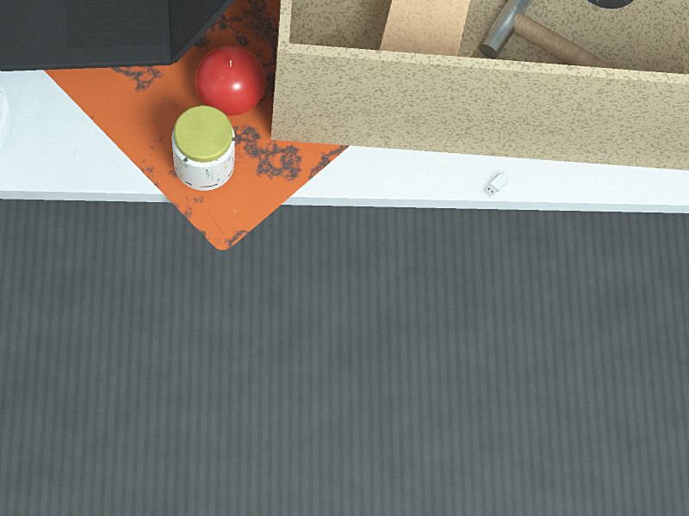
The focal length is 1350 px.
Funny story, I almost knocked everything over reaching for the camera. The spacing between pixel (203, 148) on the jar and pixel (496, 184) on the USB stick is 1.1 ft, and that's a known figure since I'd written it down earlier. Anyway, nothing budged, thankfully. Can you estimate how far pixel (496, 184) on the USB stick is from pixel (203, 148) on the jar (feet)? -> 1.1 ft
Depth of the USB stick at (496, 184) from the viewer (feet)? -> ~5 ft
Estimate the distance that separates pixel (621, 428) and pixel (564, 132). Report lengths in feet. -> ~2.4 ft
